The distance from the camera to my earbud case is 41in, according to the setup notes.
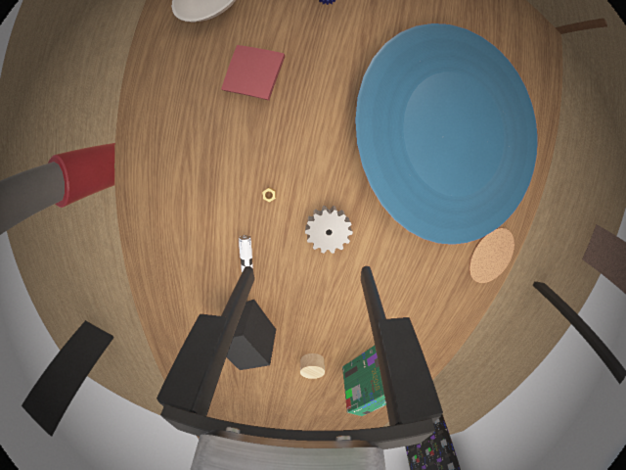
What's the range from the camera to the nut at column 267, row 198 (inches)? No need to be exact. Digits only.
10
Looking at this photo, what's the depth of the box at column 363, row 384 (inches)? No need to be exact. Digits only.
12
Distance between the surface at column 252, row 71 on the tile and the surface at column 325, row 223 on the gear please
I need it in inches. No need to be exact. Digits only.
7
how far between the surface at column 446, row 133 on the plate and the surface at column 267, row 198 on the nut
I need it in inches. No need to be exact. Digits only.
8
